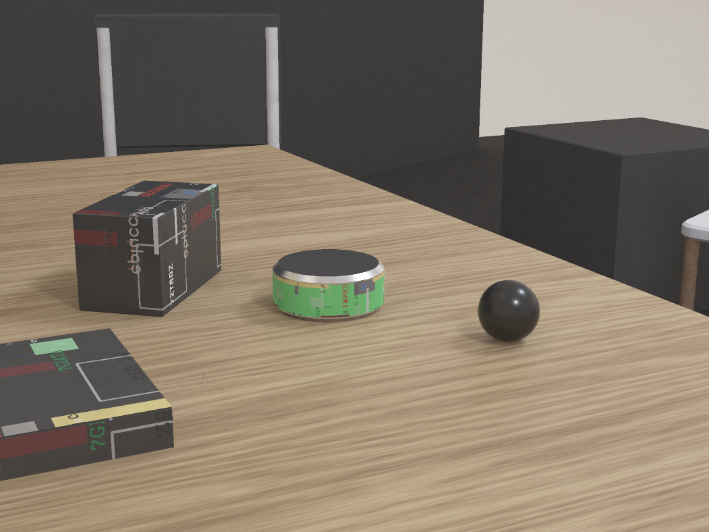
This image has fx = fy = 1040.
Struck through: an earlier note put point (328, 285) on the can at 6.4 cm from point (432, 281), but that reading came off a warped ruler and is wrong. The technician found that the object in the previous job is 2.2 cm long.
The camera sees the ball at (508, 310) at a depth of 70.3 cm.
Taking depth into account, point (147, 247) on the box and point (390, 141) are 440.6 cm apart.
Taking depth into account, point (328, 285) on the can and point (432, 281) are 14 cm apart.
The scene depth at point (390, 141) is 511.6 cm.
